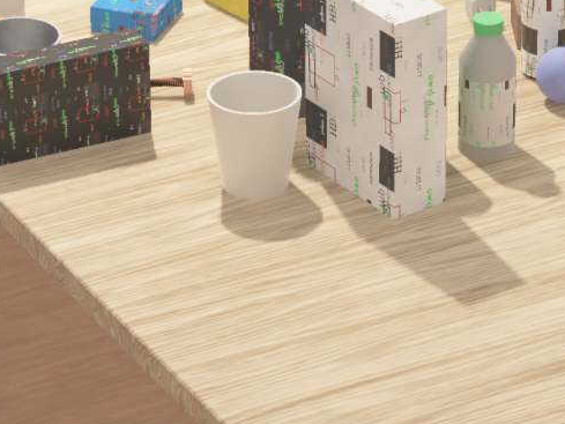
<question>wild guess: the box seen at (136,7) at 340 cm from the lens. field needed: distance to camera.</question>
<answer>429 cm</answer>
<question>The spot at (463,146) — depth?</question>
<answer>405 cm</answer>
